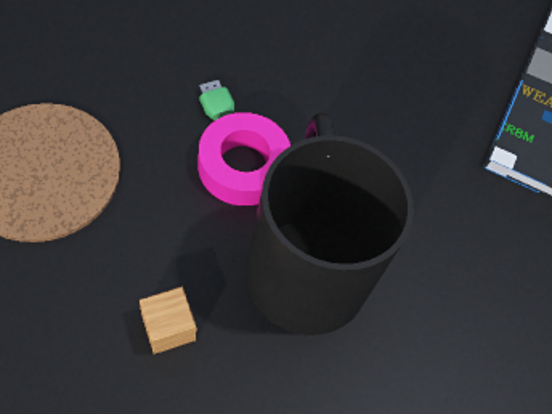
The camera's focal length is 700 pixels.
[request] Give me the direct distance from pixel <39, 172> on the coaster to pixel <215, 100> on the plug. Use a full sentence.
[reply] A straight line from pixel <39, 172> on the coaster to pixel <215, 100> on the plug would be 12.6 cm long.
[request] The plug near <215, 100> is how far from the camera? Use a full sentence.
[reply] Relative to the camera, the plug near <215, 100> sits at a depth of 47.4 cm.
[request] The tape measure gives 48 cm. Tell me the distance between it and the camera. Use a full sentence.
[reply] The z-distance from the camera to the plug near <215, 100> is 48 cm.
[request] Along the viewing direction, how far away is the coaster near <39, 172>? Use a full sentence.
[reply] The distance from the camera to the coaster near <39, 172> is 44.5 cm.
